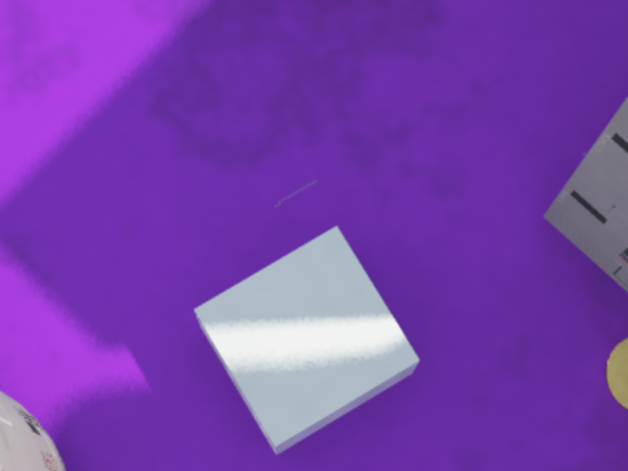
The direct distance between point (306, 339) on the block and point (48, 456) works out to 2.6 in.
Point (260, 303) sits 15.3 in from the camera.
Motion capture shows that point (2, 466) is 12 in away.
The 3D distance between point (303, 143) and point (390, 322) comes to 2.4 in.
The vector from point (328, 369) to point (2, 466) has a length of 4.1 in.
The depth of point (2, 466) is 12 in.
